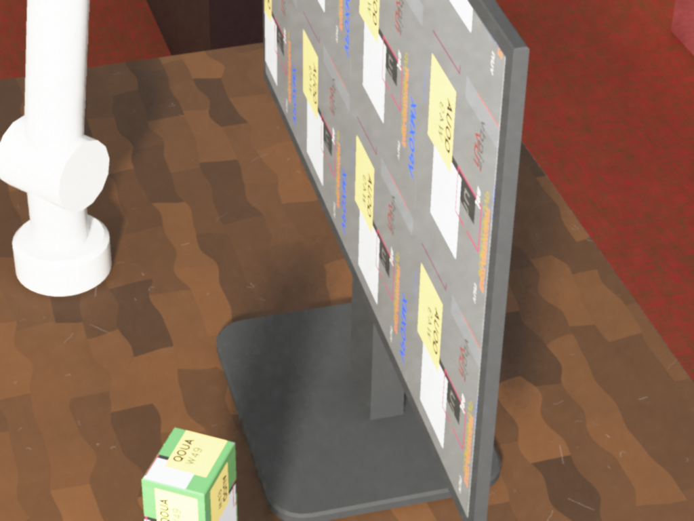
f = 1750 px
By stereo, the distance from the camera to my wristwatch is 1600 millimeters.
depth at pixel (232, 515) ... 1001 millimeters
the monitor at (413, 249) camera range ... 1043 millimeters
